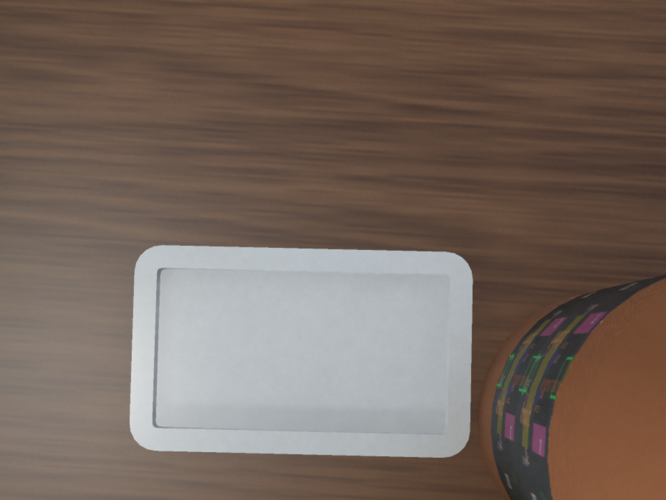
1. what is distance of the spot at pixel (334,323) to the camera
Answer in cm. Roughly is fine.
45cm
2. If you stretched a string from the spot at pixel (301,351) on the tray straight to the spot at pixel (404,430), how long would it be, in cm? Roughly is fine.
4cm
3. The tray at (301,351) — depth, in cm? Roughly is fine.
45cm
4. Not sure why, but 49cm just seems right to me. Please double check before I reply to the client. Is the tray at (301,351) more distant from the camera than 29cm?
Yes
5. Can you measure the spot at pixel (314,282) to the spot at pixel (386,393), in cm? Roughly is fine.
4cm
